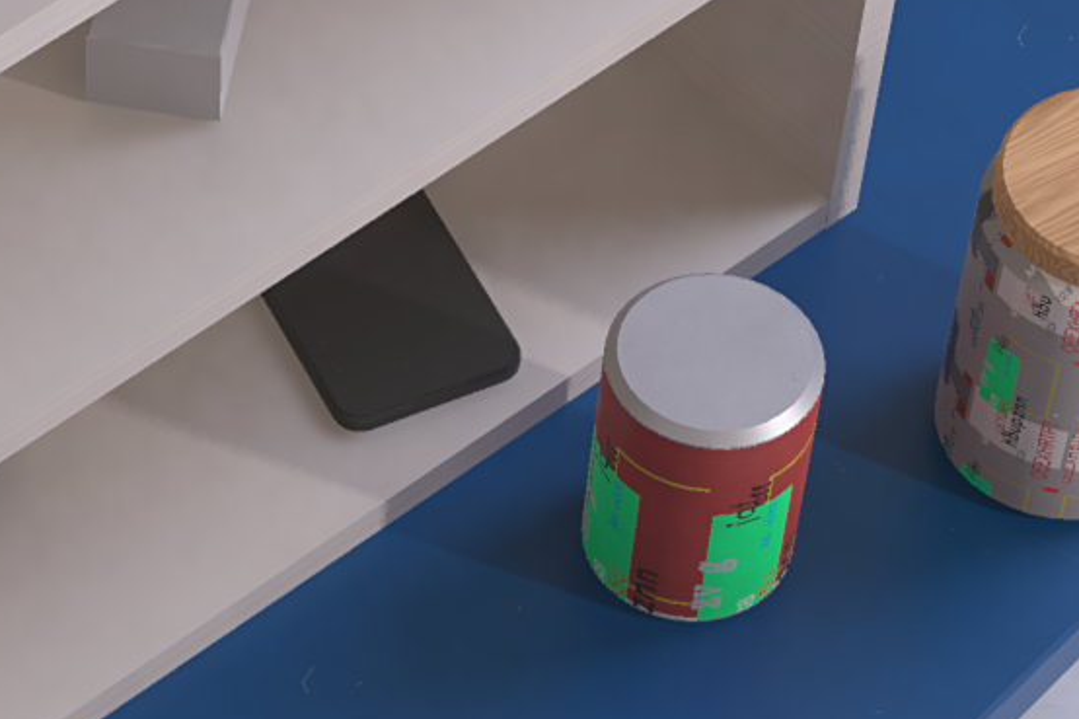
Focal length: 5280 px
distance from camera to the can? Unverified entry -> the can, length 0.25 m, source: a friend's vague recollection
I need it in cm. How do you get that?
Actual size: about 12.5 cm
Edge pixels: (681, 620), (725, 274)
Apparent size = sqrt((725 - 681)^2 + (620 - 274)^2) = 349 px
Depth = focal length * actual size / apparent size = 5280 * 12.5 / 349 = 189.1 cm
